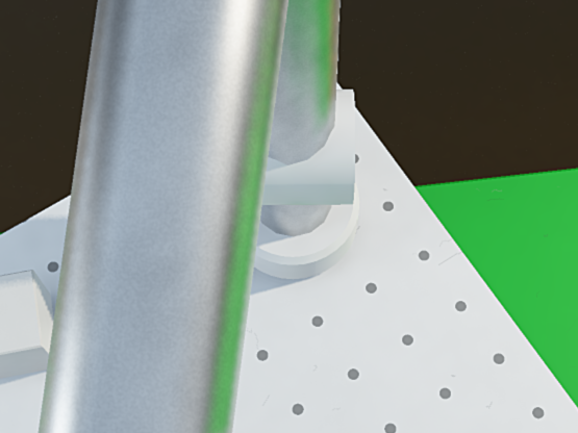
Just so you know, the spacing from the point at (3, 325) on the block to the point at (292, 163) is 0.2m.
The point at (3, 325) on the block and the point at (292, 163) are 0.2m apart.
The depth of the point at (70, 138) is 1.12m.
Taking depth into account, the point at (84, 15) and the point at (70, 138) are 0.22m apart.
